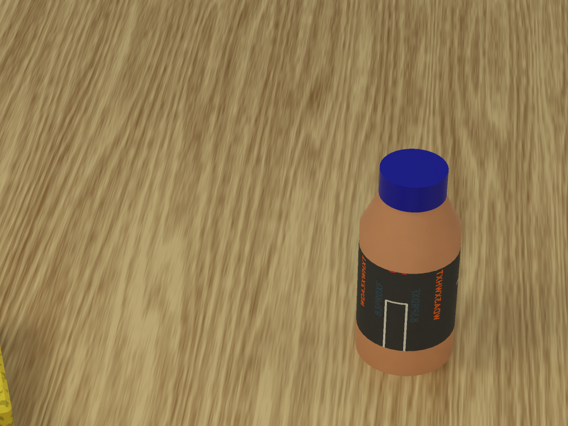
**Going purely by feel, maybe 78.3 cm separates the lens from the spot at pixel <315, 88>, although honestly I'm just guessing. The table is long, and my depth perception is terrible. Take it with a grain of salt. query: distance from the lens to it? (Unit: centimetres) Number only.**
99.1

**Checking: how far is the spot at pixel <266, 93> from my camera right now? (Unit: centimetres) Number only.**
98.6

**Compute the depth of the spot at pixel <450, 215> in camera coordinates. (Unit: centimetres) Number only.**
75.7

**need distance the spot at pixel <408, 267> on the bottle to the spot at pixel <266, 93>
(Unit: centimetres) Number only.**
25.8

